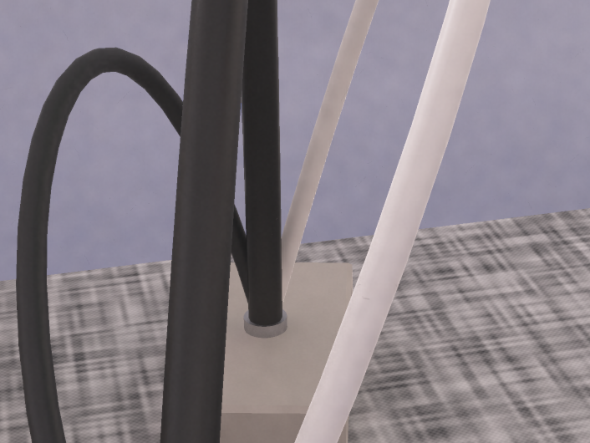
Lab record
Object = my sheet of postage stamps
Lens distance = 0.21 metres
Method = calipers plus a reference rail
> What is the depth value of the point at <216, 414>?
0.3 metres
